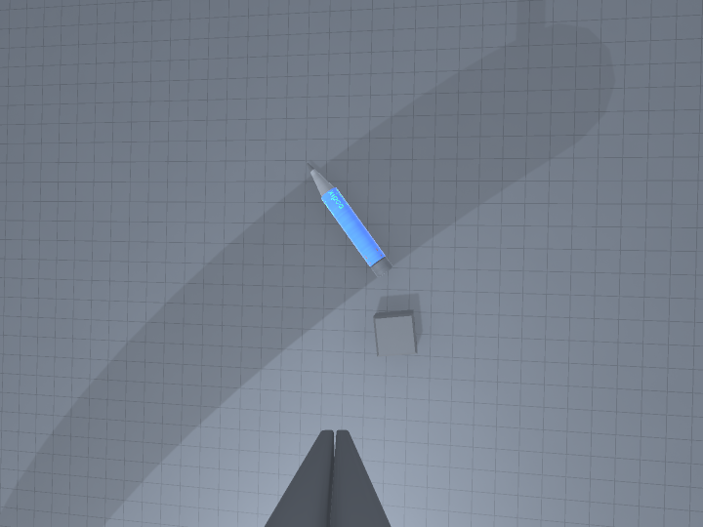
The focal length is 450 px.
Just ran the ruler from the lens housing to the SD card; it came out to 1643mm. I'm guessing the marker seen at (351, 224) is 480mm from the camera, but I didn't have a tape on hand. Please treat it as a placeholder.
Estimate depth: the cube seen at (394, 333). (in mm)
About 317mm from the camera.

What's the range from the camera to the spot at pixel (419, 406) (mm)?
343mm or so.

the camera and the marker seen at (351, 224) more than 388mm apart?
no

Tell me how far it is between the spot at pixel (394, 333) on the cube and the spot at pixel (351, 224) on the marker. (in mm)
My estimate is 85mm.

